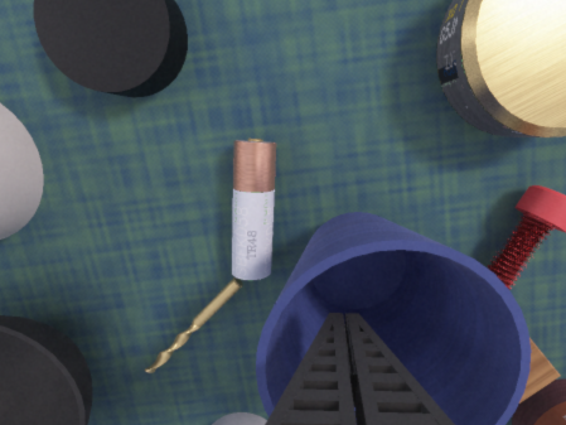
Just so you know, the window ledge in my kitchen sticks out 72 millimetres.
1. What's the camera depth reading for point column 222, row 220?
About 180 millimetres.
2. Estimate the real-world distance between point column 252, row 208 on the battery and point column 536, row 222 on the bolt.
About 143 millimetres.
